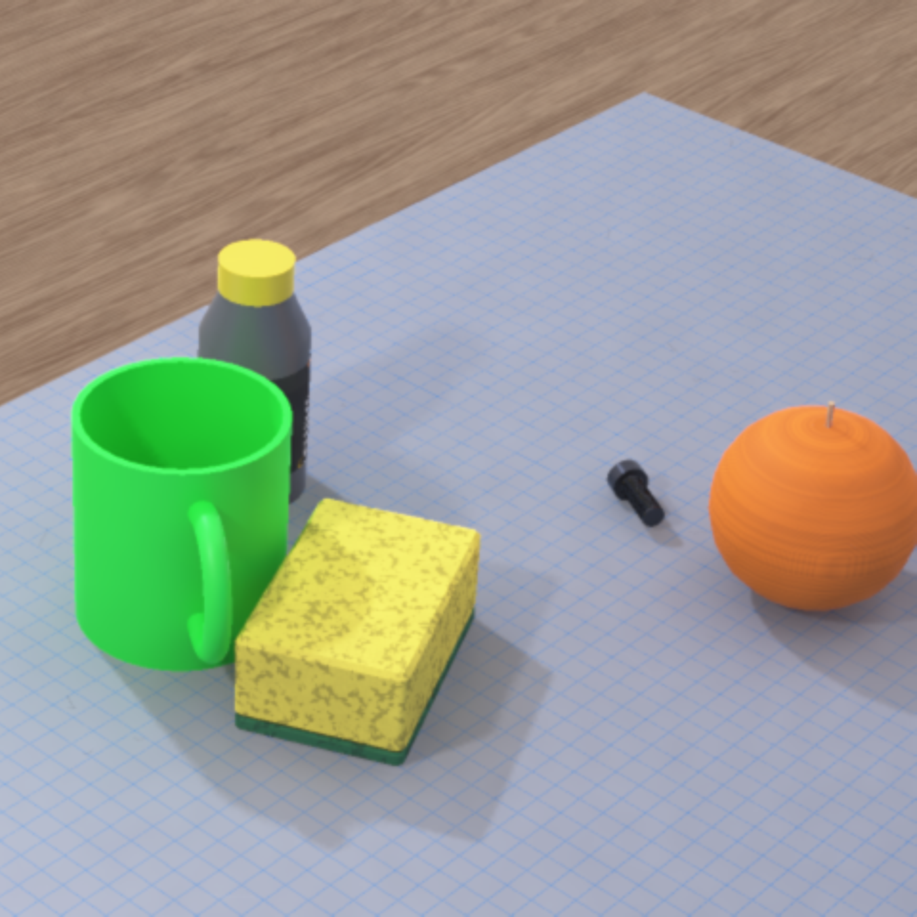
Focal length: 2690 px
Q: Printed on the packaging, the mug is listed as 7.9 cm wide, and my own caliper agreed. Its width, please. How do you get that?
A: Real size = 7.9 cm (as stated)
So the width is 7.9 cm.
